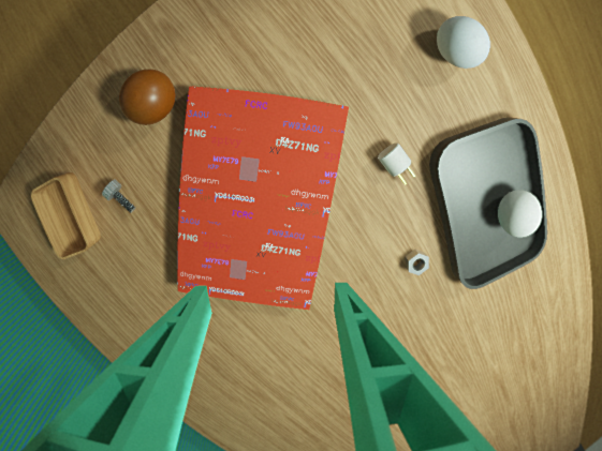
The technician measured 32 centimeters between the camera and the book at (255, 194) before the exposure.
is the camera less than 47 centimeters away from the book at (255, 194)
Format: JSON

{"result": true}

